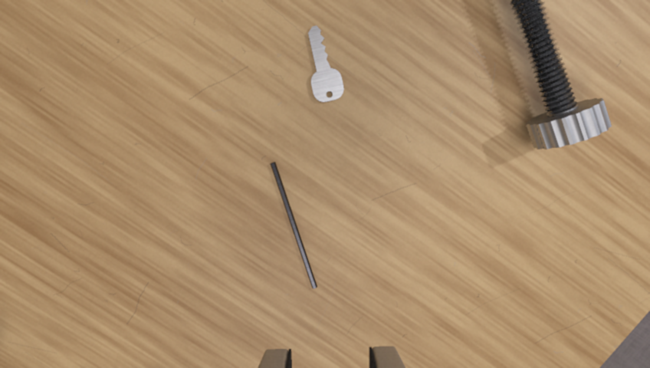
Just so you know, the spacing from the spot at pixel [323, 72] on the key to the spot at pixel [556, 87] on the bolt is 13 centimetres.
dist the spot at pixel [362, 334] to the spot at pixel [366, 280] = 4 centimetres
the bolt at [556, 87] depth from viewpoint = 21 centimetres
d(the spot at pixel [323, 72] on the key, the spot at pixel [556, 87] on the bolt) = 13 centimetres
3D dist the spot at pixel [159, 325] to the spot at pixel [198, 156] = 12 centimetres
